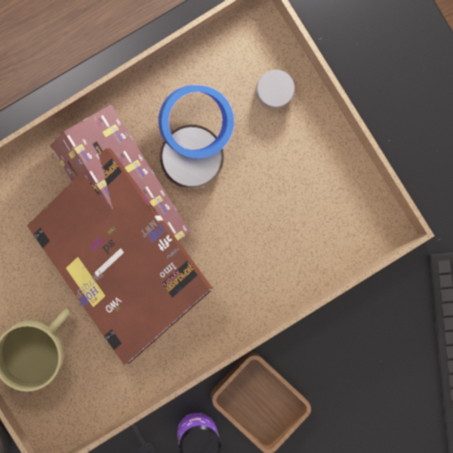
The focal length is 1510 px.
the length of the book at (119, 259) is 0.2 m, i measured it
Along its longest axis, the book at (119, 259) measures 0.2 m.
